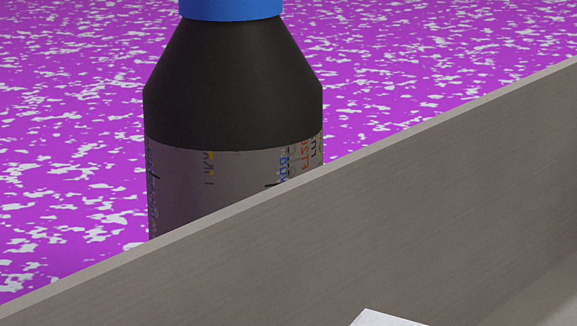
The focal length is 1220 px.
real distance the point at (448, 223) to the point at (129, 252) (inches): 5.2
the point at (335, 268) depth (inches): 12.1
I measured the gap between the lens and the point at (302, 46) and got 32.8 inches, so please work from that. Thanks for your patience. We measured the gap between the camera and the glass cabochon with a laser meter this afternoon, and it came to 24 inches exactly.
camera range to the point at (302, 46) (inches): 32.8
